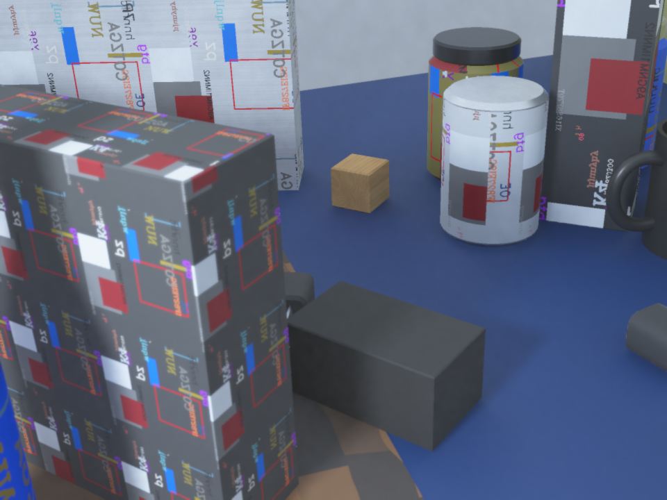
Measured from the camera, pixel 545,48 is 126.8 inches away.
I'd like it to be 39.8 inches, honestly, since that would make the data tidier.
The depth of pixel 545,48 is 126.8 inches.
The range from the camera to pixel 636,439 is 17.2 inches.
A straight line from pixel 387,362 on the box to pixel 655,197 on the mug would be 11 inches long.
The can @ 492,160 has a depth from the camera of 23.4 inches.
